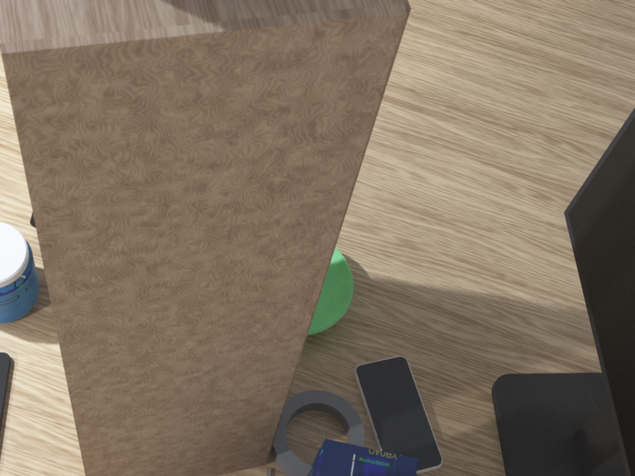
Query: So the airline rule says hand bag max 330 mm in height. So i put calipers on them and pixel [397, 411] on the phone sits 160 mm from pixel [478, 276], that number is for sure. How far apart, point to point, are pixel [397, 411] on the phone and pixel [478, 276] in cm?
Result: 16 cm
